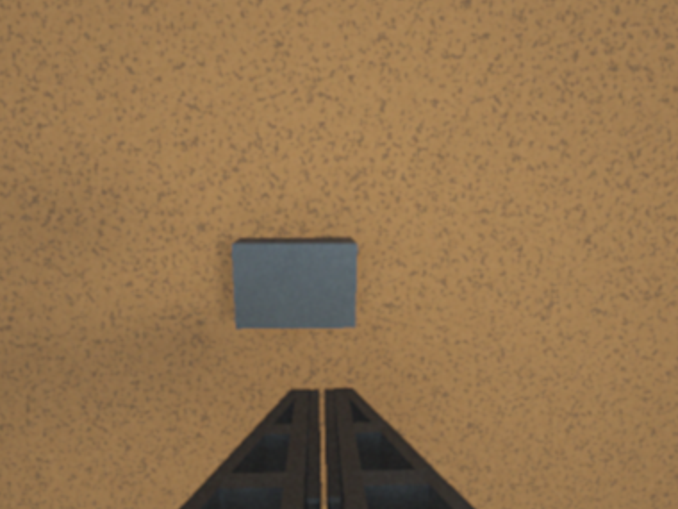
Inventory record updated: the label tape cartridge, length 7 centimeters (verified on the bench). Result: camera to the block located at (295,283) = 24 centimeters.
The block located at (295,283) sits 24 centimeters from the camera.
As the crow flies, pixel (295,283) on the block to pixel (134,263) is 11 centimeters.
